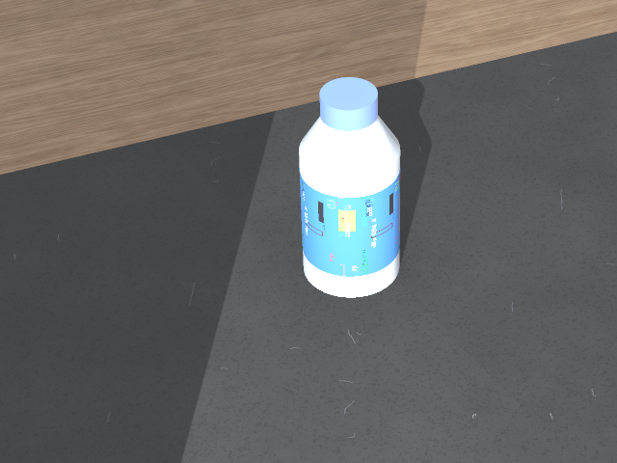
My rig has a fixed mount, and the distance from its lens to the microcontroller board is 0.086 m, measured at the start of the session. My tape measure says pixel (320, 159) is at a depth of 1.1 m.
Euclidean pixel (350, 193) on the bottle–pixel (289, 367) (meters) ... 0.121
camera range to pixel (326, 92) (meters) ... 1.095
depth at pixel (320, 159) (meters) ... 1.1
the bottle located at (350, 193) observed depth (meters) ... 1.102
